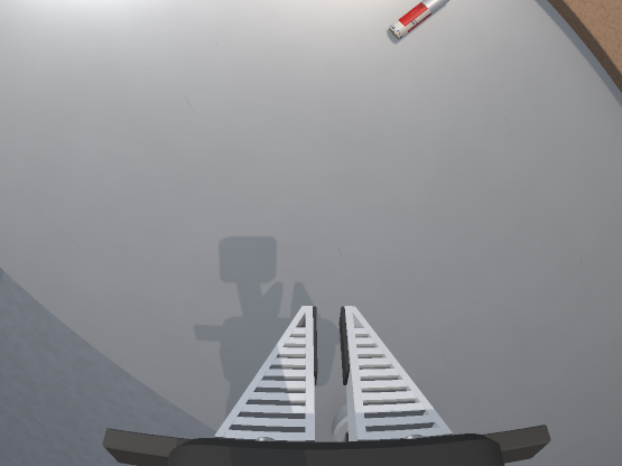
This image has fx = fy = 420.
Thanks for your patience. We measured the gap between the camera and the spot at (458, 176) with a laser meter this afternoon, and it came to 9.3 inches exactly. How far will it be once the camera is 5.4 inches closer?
3.9 inches

